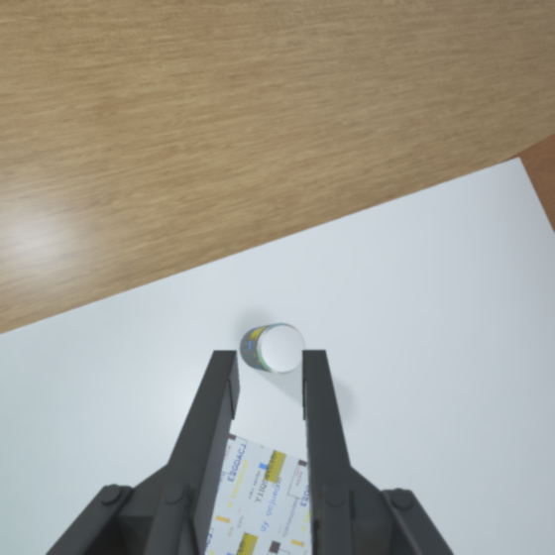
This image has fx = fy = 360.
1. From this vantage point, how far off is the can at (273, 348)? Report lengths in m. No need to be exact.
0.45 m
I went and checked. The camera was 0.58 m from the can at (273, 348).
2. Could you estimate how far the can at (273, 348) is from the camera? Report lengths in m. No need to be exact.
0.58 m
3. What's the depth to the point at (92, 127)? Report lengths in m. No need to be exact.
1.81 m
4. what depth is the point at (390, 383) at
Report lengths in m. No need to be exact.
0.81 m
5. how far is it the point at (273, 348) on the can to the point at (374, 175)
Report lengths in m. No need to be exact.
1.98 m
